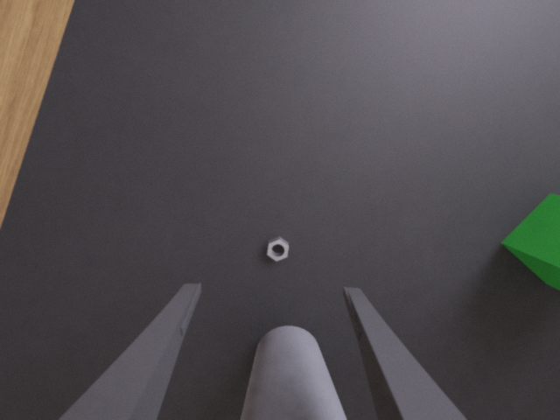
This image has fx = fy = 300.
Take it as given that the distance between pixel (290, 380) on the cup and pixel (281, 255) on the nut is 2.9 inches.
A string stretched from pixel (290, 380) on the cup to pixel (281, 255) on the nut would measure 2.9 inches.
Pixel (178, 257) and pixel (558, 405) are 12.7 inches apart.
